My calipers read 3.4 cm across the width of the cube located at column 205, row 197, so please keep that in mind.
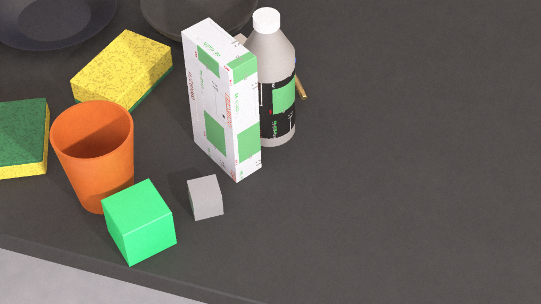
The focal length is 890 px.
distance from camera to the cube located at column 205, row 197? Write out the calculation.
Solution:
Actual size = 3.4 cm (from the question)
Edge pixels: (190, 201), (220, 193)
Apparent size = sqrt((220 - 190)**2 + (201 - 193)**2) = 31 px
Distance = focal length * actual size / apparent size = 890 * 3.4 / 31 = 97.6 cm
